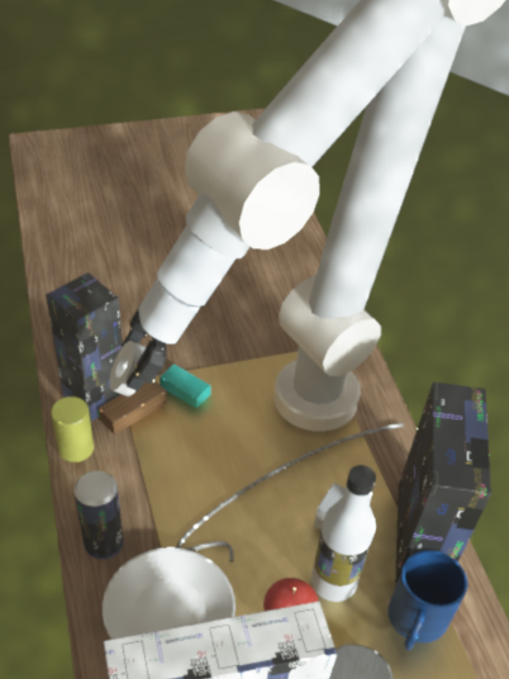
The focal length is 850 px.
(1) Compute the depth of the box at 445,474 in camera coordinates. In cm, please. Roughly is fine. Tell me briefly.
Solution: Roughly 95 cm from the viewpoint.
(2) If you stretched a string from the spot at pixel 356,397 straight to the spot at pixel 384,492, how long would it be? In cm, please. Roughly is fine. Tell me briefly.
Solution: approx 15 cm
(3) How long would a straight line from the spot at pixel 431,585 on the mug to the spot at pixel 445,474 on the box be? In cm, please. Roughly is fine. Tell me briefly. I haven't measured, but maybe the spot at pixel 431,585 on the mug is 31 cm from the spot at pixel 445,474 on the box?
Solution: Looks like 20 cm.
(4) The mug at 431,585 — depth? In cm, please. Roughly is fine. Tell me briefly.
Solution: It's about 107 cm away.
